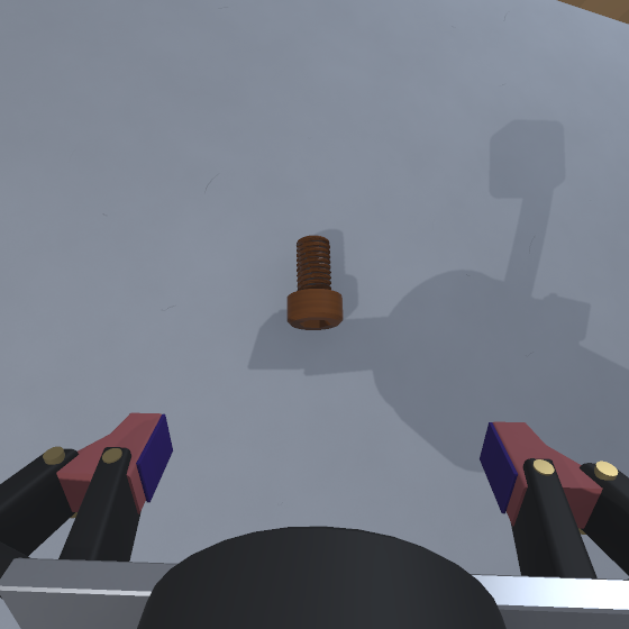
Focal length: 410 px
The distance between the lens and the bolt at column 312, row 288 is 8.9 inches.
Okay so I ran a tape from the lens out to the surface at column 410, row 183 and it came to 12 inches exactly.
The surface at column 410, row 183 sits 12 inches from the camera.
